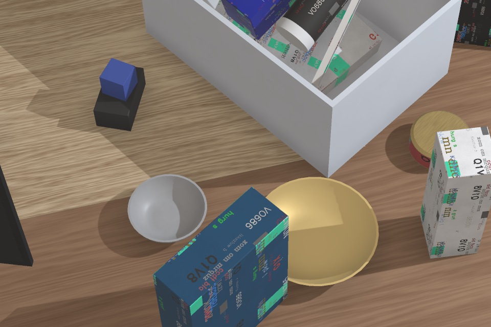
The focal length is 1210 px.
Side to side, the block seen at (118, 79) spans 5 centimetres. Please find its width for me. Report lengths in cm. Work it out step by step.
Actual size ≈ 5.0 cm, as given
Answer: 5.0 cm
